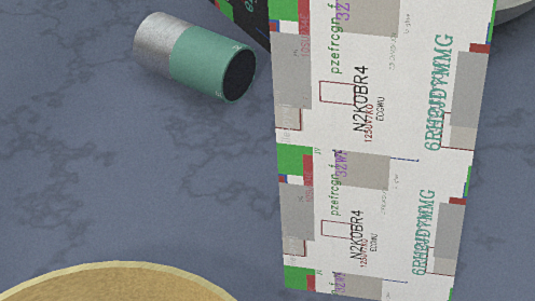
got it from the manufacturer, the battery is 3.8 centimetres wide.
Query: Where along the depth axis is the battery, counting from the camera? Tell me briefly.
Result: That's 53.4 centimetres.
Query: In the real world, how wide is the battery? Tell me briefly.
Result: 3.8 centimetres wide.
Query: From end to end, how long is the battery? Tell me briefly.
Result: 8.1 centimetres end to end.
